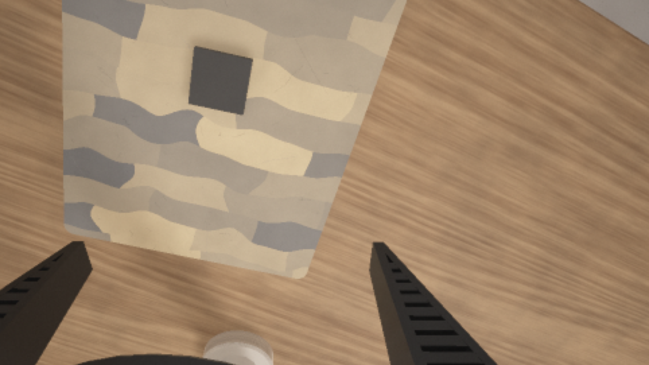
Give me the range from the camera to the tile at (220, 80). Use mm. 307
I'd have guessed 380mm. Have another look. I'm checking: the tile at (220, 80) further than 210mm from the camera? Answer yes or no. Yes.
